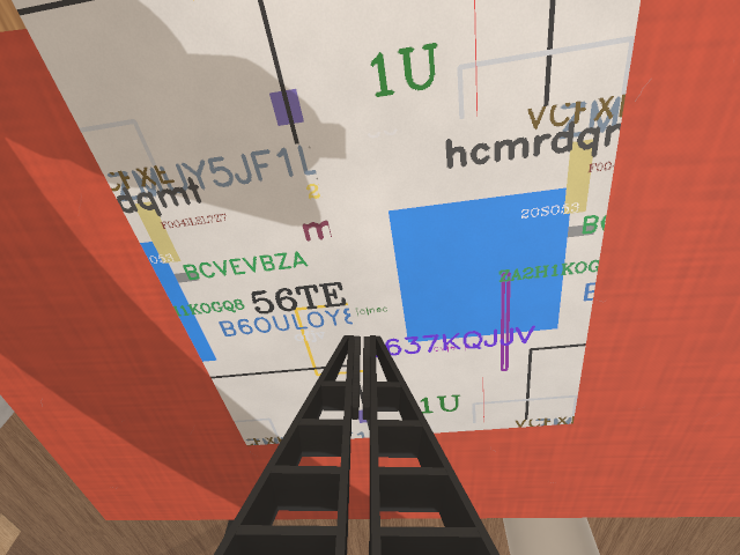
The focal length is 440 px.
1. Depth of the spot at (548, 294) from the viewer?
~0.214 m
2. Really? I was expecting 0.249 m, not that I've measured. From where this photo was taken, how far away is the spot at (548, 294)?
~0.214 m
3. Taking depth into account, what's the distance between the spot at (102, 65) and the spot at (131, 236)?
~0.075 m
